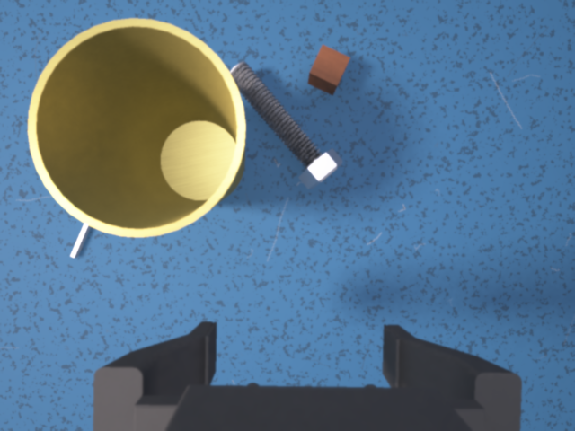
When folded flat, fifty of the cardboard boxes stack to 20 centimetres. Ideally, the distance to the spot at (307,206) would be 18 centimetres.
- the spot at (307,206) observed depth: 23 centimetres
